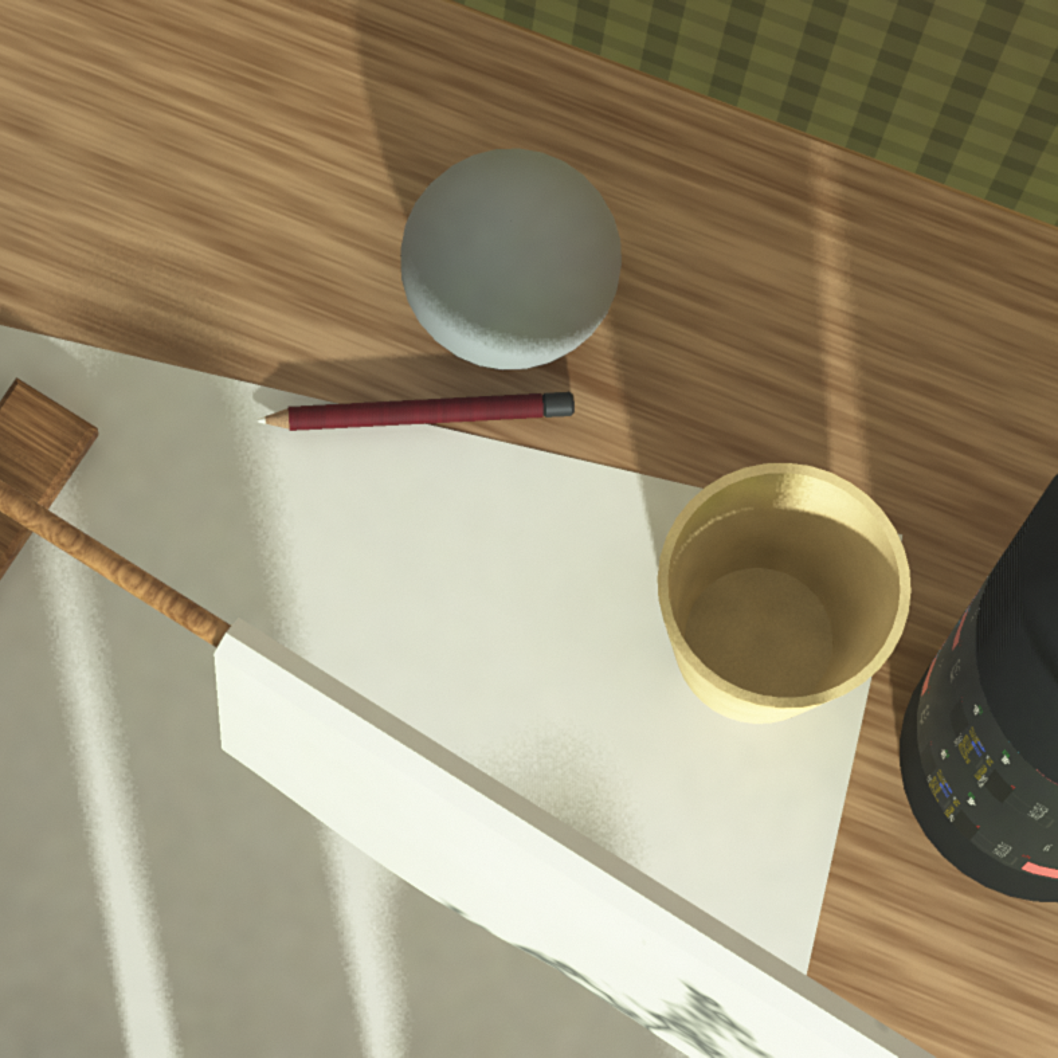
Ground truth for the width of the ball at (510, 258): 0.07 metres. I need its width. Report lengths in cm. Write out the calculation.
Physical size = 7.0 cm (from the question)
So the width is 7.0 cm.
